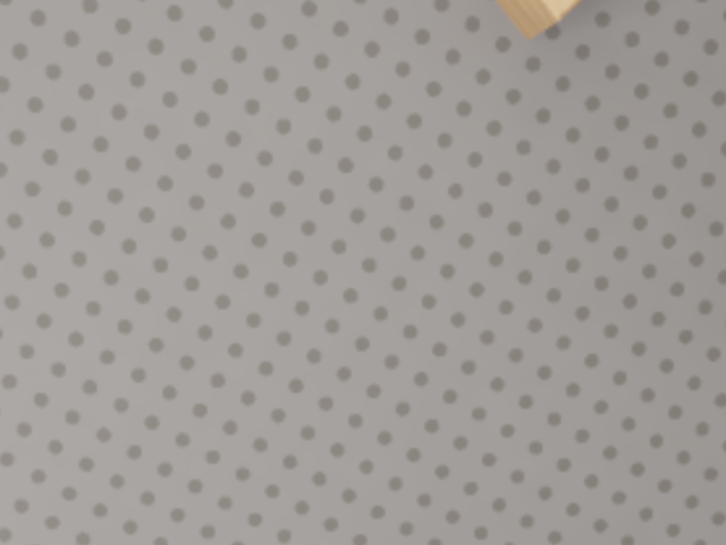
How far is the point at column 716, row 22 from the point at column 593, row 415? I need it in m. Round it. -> 0.12 m
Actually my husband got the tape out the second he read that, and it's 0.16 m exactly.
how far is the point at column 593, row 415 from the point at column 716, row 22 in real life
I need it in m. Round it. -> 0.16 m
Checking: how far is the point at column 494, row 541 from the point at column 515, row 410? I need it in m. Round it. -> 0.06 m
